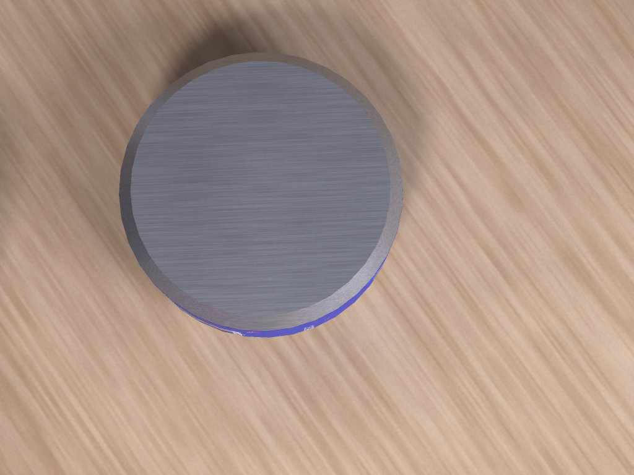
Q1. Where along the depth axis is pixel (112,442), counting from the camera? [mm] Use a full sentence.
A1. The camera sees pixel (112,442) at a depth of 386 mm.

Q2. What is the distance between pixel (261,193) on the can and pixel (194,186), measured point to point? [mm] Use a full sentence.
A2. The segment joining pixel (261,193) on the can and pixel (194,186) has a length of 20 mm.

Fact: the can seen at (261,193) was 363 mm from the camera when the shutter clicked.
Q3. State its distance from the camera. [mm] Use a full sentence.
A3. The range from the camera to the can seen at (261,193) is 363 mm.

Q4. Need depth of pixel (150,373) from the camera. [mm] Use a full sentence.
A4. The distance between the lens and pixel (150,373) is 390 mm.

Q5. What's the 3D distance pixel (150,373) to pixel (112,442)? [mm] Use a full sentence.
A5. From pixel (150,373) to pixel (112,442) it is 25 mm.

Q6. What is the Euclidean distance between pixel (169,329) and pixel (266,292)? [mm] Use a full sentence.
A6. In the real scene, pixel (169,329) and pixel (266,292) are separated by 48 mm, point to point.

